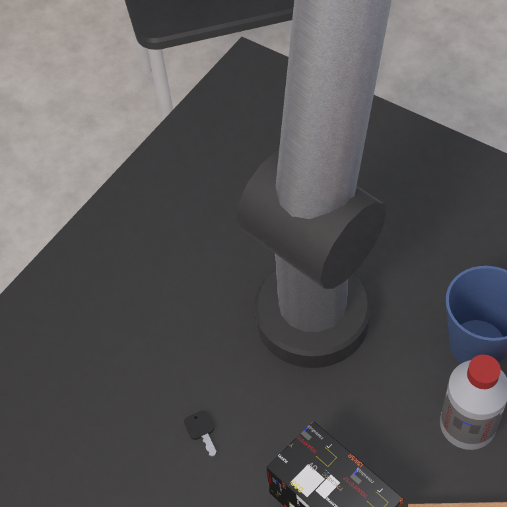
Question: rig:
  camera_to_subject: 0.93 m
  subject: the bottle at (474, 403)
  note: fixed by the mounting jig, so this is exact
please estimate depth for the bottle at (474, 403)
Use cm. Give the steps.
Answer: Depth ≈ 93.0 cm (from the question)
So the depth is 93.0 cm.
